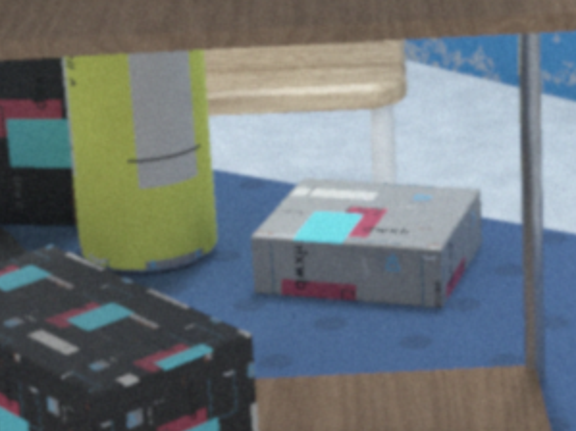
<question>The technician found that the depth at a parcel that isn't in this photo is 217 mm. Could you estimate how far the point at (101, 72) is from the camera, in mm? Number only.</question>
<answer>947</answer>
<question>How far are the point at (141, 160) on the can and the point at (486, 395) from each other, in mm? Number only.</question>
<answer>215</answer>
